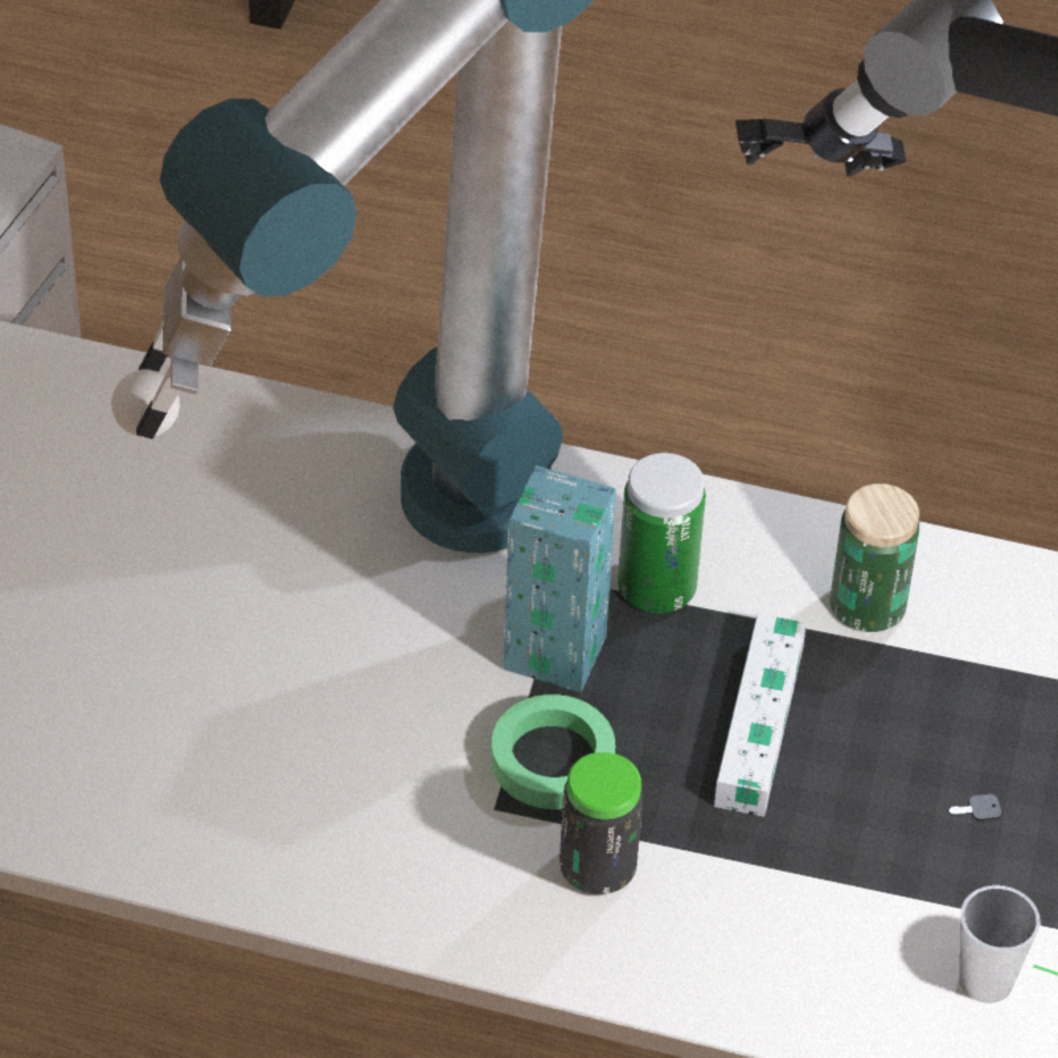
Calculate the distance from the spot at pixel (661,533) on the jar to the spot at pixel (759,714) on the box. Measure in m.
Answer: 0.2 m
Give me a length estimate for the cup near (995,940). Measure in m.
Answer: 0.1 m
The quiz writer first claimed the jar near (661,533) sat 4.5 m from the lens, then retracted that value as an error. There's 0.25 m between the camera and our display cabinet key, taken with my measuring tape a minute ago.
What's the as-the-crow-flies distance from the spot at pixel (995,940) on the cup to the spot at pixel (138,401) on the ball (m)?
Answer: 0.9 m
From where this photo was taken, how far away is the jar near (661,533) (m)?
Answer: 3.2 m
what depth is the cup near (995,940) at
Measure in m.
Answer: 3 m
